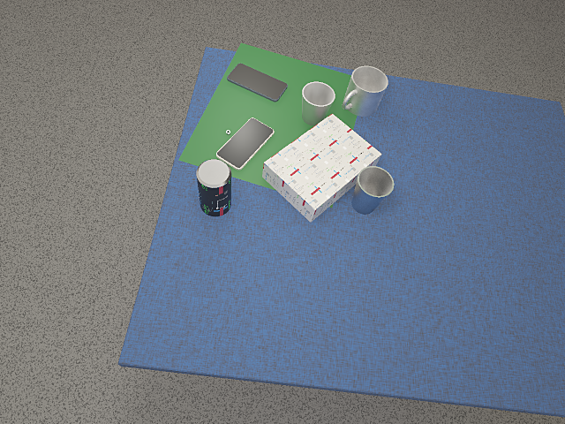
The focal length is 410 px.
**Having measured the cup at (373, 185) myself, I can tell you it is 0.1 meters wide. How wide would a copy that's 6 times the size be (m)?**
0.6

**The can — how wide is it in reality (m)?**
0.061

